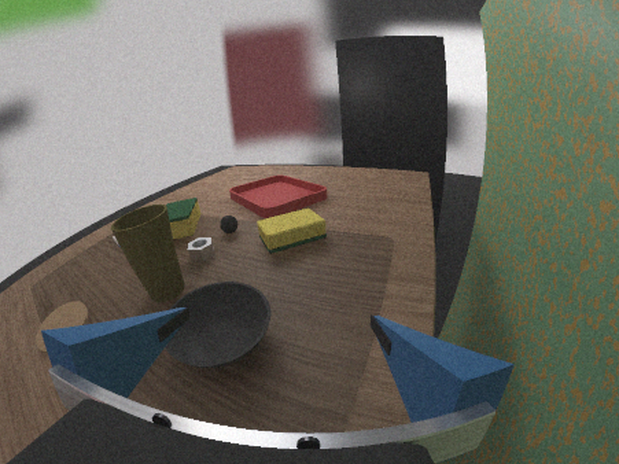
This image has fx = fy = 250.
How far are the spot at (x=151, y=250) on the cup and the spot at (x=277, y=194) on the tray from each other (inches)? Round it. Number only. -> 15
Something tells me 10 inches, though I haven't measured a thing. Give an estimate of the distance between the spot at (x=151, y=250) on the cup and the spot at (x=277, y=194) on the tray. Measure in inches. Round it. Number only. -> 15
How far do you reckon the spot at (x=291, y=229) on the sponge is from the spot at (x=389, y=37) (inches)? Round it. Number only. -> 61
